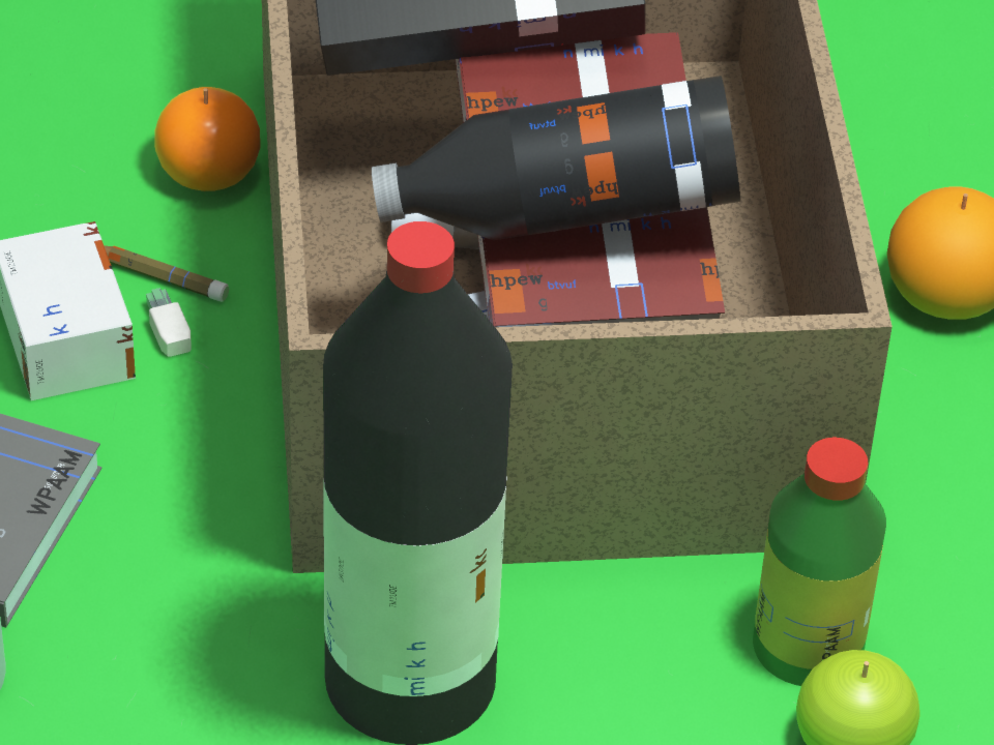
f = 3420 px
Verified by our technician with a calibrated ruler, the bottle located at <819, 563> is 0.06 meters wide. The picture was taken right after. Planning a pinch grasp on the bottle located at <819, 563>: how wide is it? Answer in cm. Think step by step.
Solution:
Real size = 6.0 cm (your figure)
So the width is 6.0 cm.
